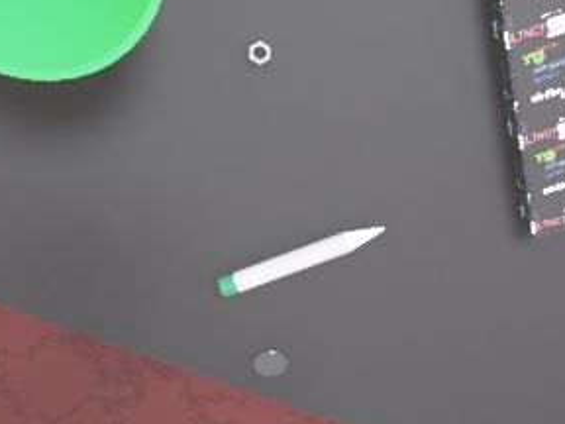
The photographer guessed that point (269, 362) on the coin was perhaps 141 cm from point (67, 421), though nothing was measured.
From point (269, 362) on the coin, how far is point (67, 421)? It comes to 127.2 cm.
